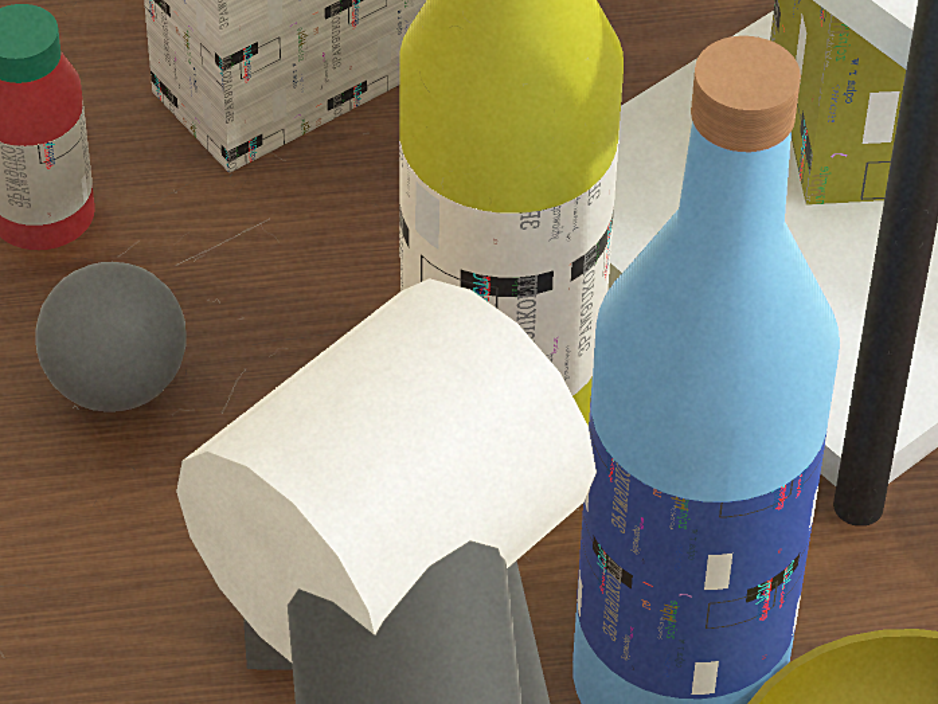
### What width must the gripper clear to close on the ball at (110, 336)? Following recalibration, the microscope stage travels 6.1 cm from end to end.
5.6 cm

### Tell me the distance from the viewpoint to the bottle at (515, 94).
99.2 cm

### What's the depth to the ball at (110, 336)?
111.6 cm

